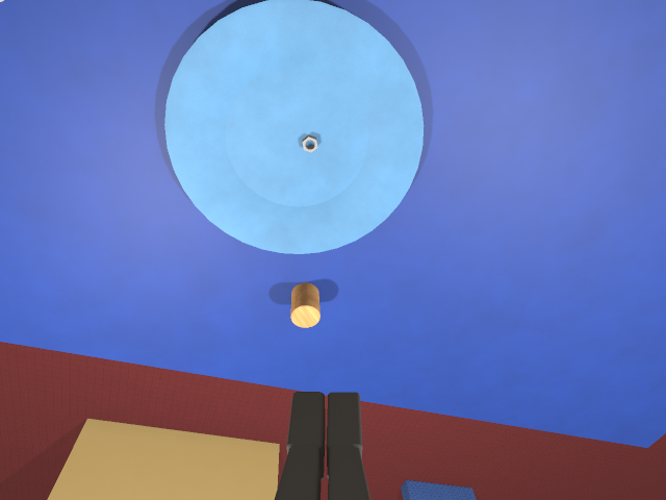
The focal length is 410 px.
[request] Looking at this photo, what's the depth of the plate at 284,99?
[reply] about 14 inches
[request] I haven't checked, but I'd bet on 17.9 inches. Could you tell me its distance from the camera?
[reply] about 14 inches
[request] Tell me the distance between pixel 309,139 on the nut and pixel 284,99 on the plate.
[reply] about 1.5 inches
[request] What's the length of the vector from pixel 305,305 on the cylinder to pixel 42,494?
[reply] about 101.5 inches
